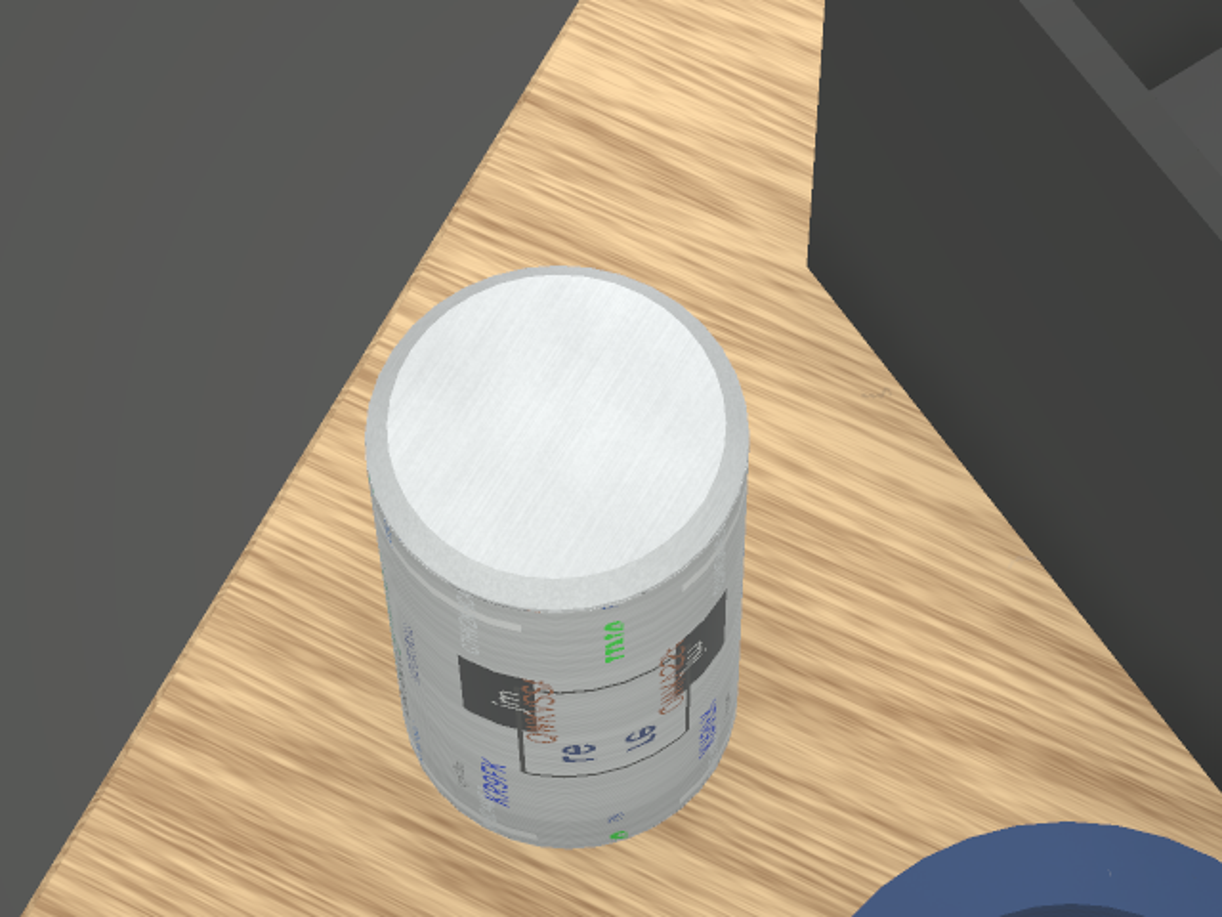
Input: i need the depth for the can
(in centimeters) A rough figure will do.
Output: 68 cm
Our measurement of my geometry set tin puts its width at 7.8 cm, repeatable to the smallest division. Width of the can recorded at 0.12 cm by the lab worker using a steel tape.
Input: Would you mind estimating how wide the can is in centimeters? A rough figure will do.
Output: About 6 cm, going by the photo. Is 0.12 cm a typo?
